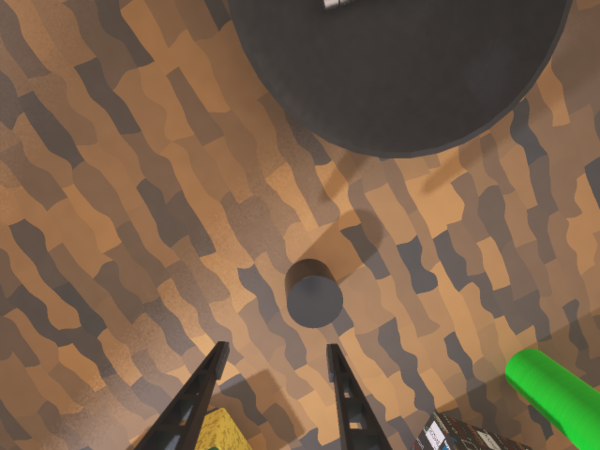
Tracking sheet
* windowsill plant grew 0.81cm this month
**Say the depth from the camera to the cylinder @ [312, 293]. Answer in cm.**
18.7cm from the camera.

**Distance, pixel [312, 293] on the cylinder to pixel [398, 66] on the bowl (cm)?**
Around 15.2cm, point to point.

